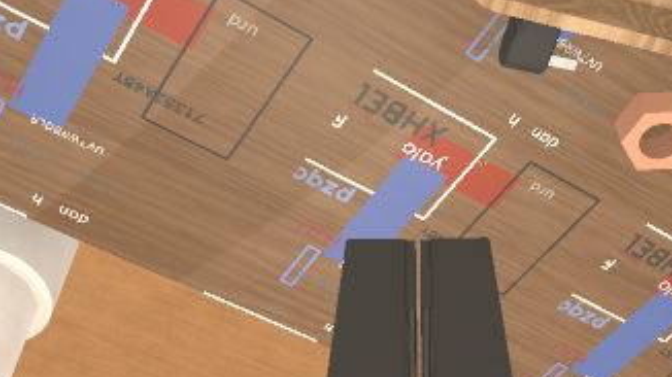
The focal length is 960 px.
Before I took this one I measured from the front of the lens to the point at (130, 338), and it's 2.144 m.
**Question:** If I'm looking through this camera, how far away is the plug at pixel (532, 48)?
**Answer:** Depth: 0.567 m.

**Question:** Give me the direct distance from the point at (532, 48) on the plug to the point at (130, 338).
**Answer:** It comes to 1.724 m.

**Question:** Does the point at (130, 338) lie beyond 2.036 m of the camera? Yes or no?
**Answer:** yes

